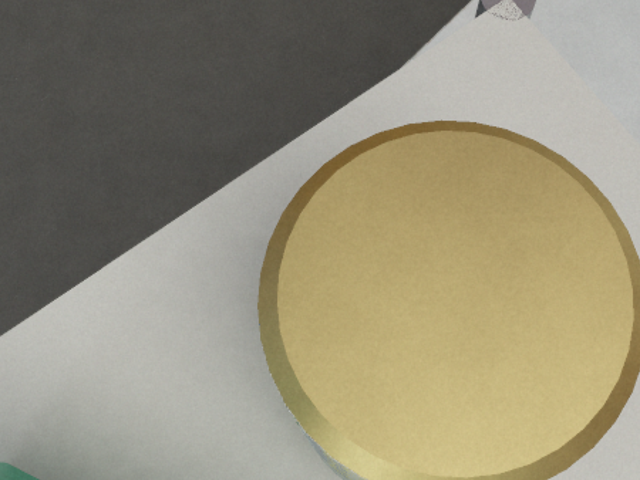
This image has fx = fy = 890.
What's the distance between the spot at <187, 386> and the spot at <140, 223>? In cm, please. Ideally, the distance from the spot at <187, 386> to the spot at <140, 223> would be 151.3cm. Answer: 124.9
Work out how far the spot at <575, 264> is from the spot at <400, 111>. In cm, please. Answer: 14
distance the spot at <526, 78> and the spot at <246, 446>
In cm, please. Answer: 15
